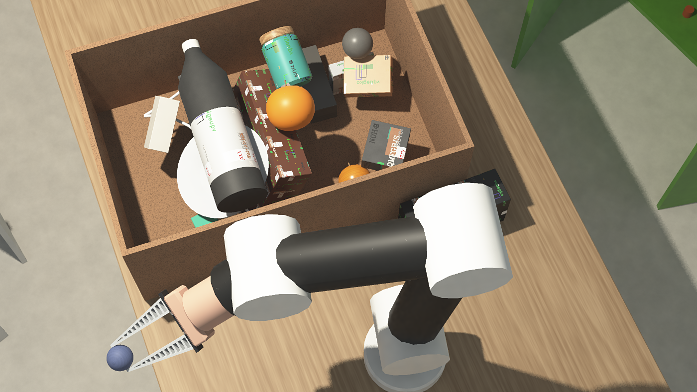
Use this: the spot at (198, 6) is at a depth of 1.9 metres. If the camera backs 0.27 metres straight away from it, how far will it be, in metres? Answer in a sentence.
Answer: It works out to 2.17 metres.
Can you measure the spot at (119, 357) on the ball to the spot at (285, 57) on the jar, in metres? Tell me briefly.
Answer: Straight line: 0.51 metres.
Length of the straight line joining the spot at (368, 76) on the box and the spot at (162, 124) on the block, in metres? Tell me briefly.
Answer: 0.33 metres
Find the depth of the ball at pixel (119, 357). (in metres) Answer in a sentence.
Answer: The camera is 1.42 metres from the ball at pixel (119, 357).
